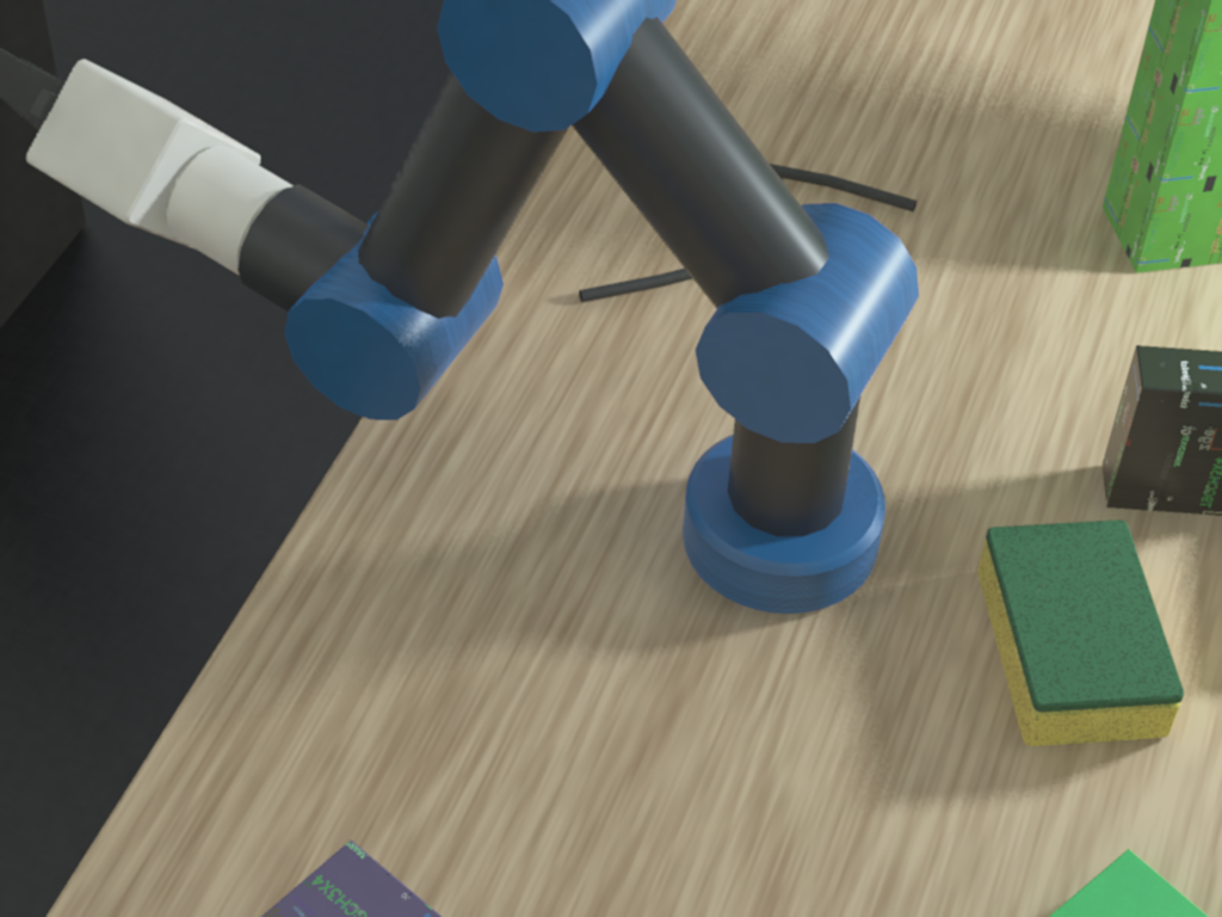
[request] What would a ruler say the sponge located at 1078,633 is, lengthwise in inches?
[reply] 4.1in
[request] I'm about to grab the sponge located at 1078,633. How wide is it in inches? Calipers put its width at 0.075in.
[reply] About 2.8in, going by the photo. Is 0.075in a typo?
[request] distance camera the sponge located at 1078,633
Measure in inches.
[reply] 37.8in
